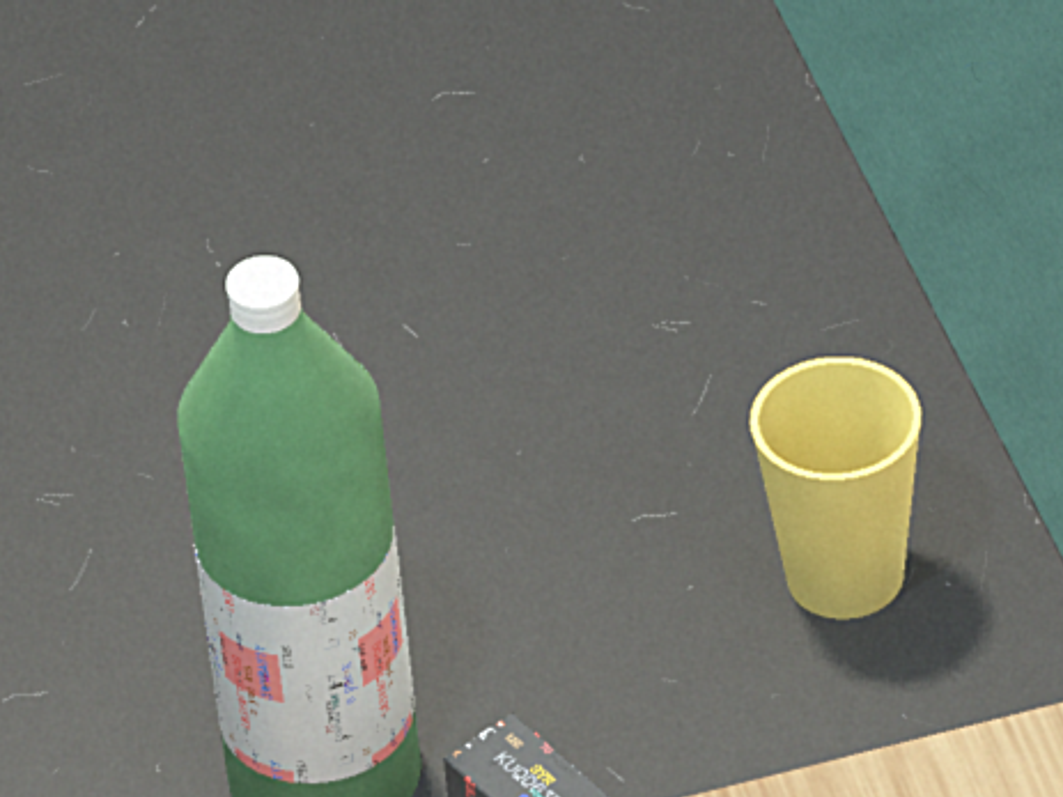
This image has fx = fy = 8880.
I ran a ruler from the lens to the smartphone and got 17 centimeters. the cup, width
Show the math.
Depth ≈ 400.8 cm
Edges: (765, 488), (912, 488)
Apparent size = 912 - 765 = 147 px
True size = depth * apparent size / focal length = 400.8 * 147 / 8880 = 6.6 cm
